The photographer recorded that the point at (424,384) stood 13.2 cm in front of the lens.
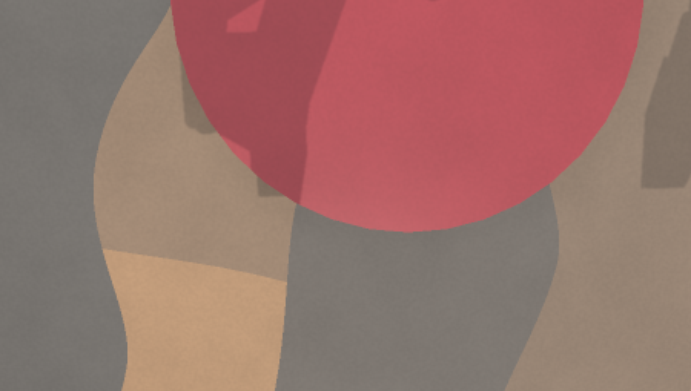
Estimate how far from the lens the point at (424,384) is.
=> 13.2 cm
